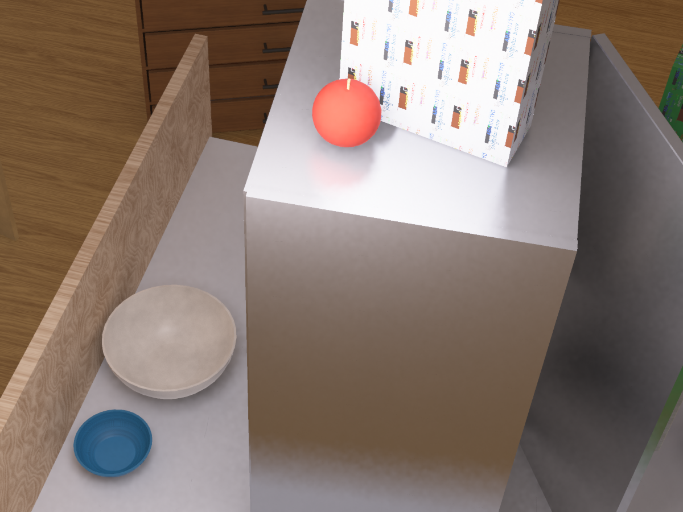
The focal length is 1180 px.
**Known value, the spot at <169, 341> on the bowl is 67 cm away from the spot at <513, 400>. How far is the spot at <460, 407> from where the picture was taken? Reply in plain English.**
116.2 cm from the camera.

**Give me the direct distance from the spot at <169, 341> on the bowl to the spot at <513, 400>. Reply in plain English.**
The stated value is 67 cm.

